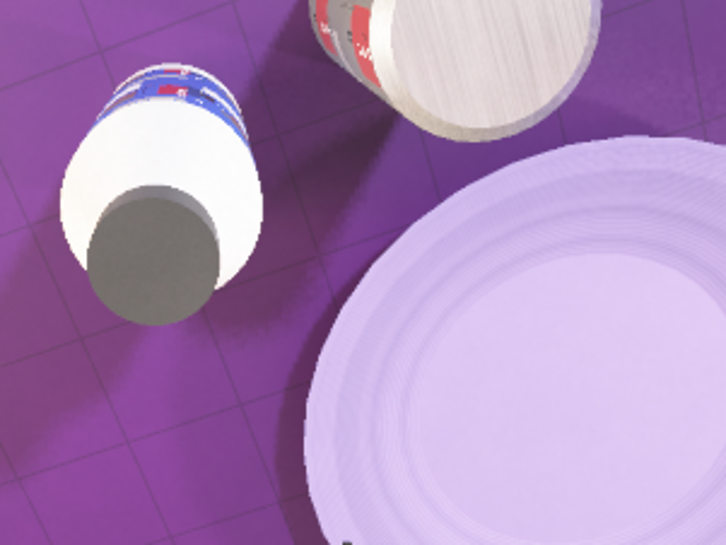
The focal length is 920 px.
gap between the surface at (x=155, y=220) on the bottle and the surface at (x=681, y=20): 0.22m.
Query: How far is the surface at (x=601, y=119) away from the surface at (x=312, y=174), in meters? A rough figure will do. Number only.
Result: 0.1
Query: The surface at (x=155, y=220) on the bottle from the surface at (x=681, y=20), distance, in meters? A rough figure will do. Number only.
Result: 0.22
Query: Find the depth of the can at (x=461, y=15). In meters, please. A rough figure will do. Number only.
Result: 0.19
